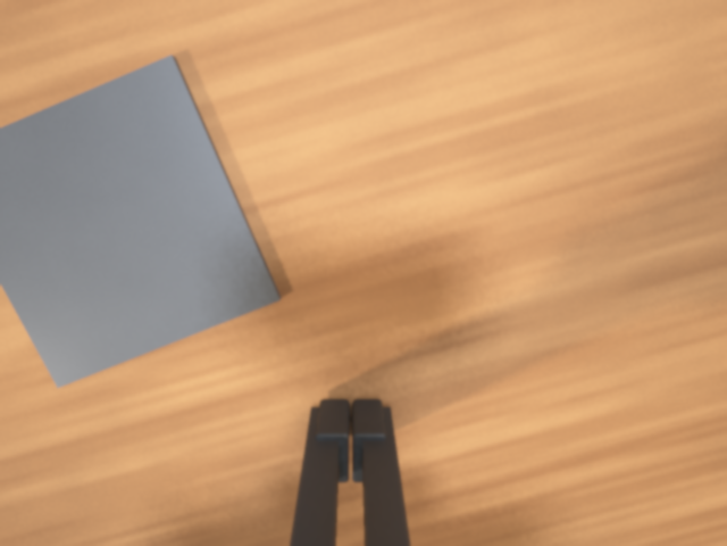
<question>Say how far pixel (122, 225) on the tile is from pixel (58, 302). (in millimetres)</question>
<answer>approximately 26 mm</answer>
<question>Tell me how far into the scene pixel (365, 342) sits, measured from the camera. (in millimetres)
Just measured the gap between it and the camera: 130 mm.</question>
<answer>130 mm</answer>
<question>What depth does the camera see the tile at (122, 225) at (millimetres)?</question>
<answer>approximately 120 mm</answer>
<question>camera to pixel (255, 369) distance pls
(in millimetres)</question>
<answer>approximately 131 mm</answer>
